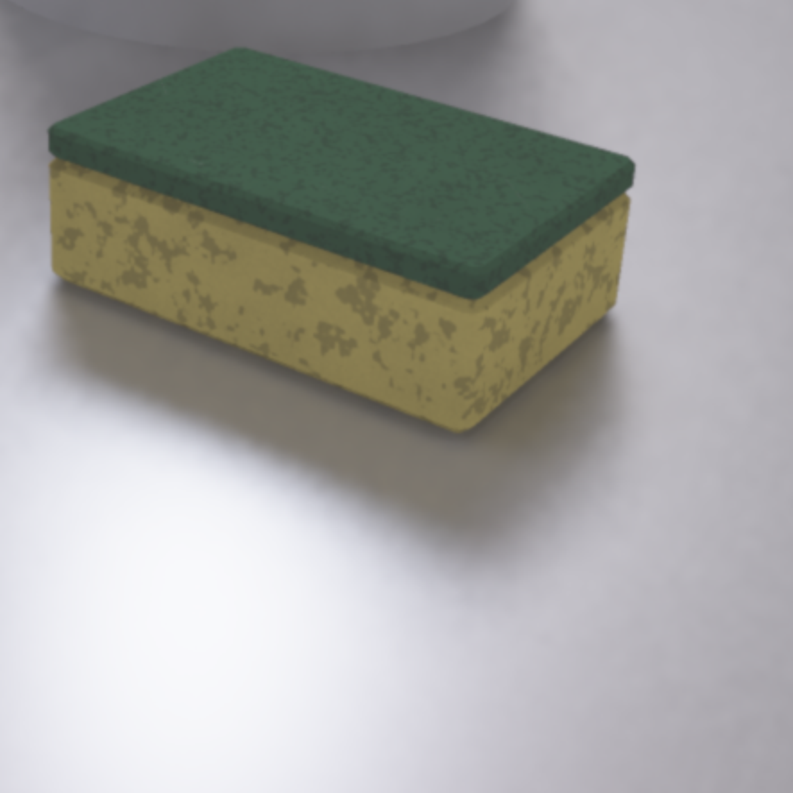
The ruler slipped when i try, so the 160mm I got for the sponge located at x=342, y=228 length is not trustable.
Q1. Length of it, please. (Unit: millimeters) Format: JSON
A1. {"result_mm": 107}

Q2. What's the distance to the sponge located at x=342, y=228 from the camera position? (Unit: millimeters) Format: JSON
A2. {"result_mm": 280}

